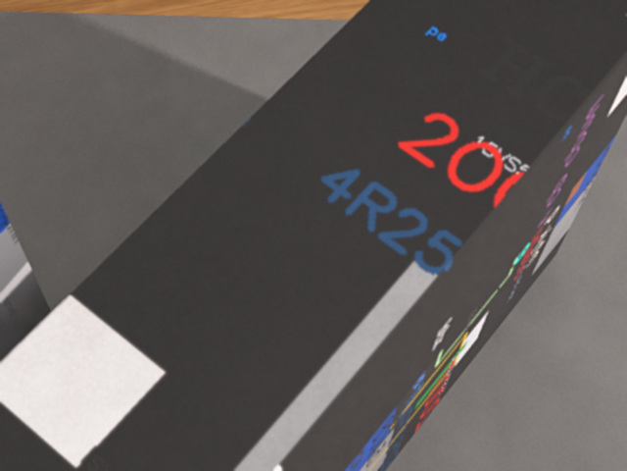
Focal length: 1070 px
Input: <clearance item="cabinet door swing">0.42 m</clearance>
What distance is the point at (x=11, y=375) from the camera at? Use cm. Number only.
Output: 22.2
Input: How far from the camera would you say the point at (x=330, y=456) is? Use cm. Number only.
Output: 25.9
